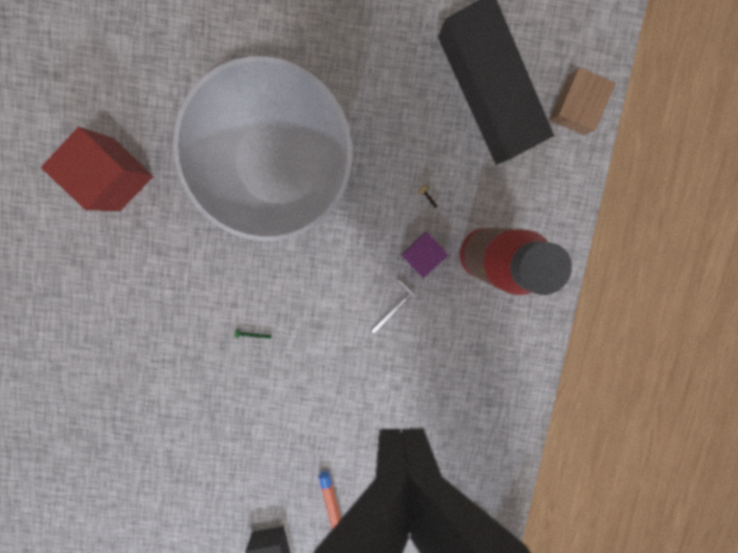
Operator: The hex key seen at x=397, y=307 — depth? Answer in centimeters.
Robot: 31.6 cm.
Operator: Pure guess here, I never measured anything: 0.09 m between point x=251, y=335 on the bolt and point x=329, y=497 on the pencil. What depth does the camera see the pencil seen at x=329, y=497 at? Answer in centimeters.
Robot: 33.3 cm.
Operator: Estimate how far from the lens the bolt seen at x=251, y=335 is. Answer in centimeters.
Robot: 31.4 cm.
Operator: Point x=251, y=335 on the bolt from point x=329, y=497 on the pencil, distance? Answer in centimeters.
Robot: 16 cm.
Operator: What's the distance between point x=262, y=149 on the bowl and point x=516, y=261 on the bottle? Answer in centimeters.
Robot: 20.3 cm.
